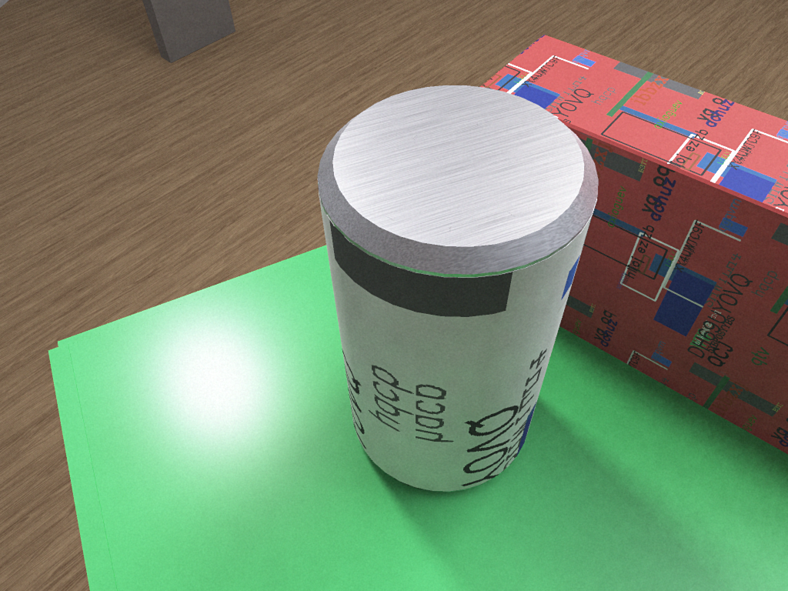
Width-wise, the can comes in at 6.2 centimetres.
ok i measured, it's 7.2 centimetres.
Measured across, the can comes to 7.2 centimetres.
